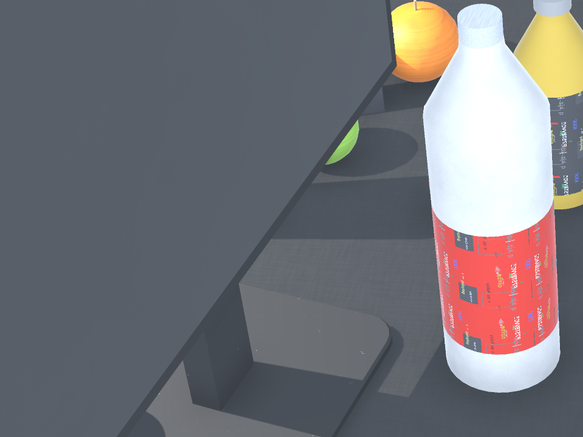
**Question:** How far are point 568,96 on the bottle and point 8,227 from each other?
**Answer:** Around 56.8 cm.

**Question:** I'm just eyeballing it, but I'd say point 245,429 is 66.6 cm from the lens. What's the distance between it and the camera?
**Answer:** Looks like 134.9 cm.

